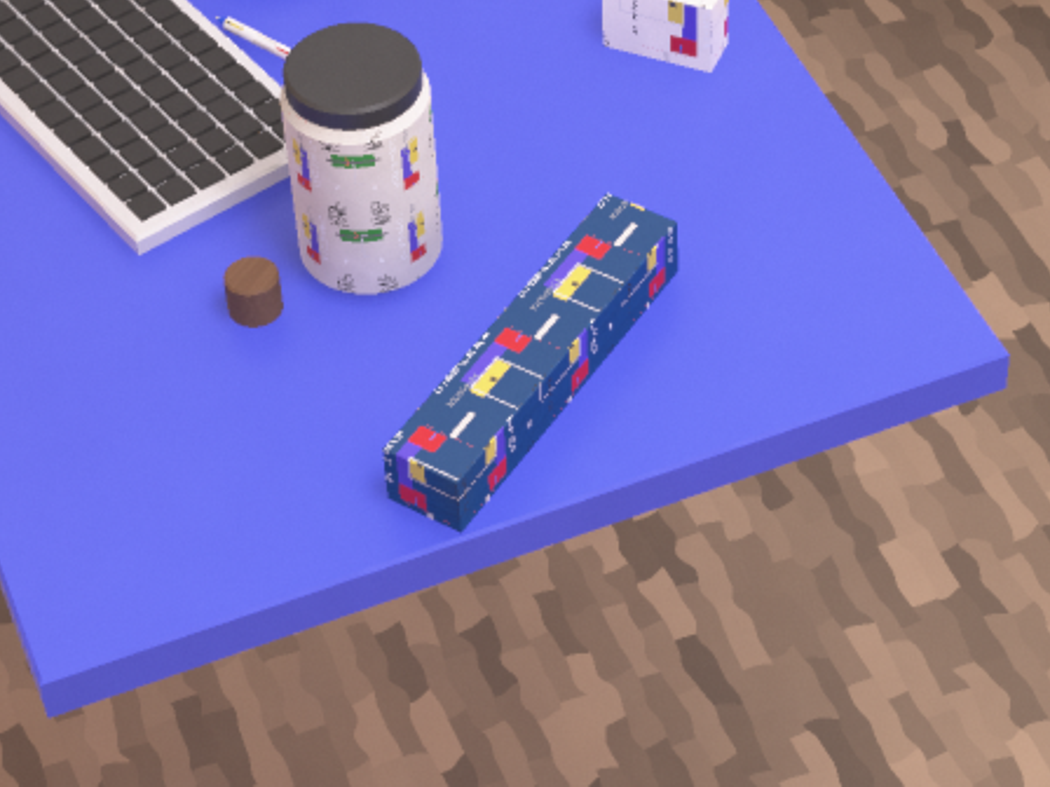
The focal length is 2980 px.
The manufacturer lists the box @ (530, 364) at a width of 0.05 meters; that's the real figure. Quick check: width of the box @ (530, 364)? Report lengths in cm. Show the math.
Actual size ~ 5.0 cm (your figure)
No estimate is needed, so the answer is 5.0 cm.
